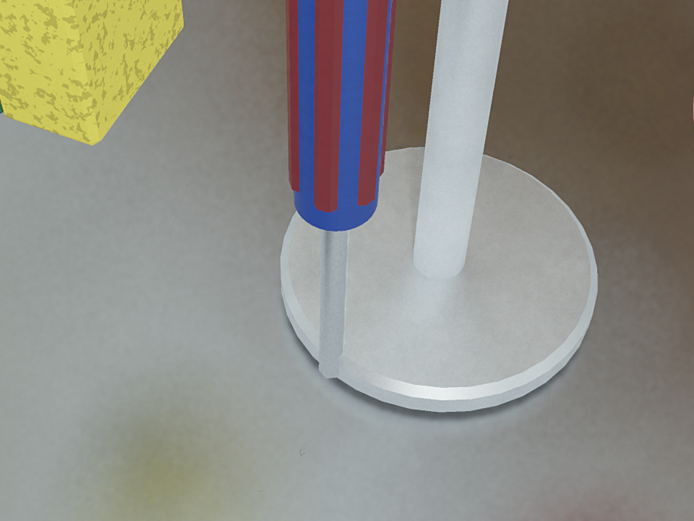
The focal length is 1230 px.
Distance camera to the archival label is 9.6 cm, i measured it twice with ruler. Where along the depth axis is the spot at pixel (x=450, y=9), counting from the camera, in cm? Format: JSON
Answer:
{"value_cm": 34.9}
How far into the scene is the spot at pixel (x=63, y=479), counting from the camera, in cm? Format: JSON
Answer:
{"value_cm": 40.8}
